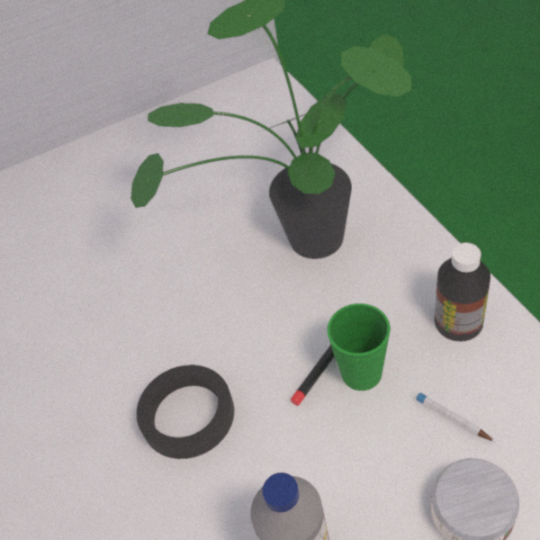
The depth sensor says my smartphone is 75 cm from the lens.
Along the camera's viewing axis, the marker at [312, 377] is 85 cm out.
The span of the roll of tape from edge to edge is 10.2 cm.
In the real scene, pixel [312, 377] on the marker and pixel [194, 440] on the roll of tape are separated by 14.7 cm, point to point.
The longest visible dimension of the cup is 9.6 cm.
